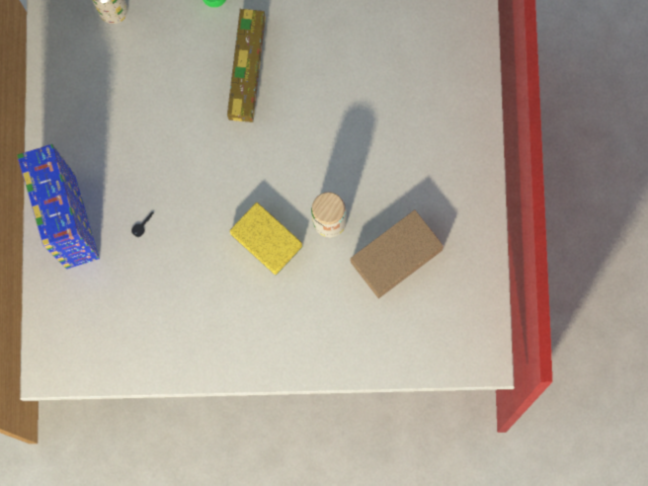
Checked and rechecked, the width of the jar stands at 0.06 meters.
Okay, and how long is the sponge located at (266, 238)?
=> About 0.12 meters
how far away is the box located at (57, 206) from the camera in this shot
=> About 2.99 meters
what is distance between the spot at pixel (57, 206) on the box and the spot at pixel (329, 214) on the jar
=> About 0.47 meters
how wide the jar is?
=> 0.06 meters
